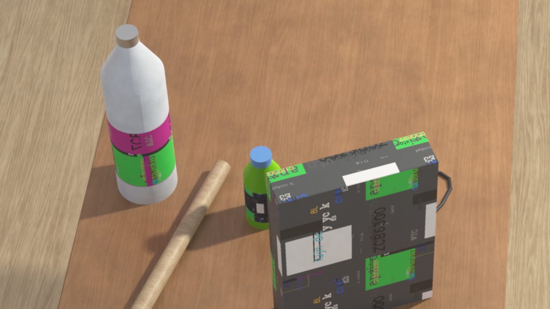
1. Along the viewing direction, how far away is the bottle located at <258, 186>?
around 2.52 m
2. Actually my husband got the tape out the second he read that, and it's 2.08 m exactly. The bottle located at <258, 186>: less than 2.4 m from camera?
yep
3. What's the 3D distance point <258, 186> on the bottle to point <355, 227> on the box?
around 0.19 m
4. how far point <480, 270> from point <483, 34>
around 0.38 m
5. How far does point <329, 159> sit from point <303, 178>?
around 0.04 m
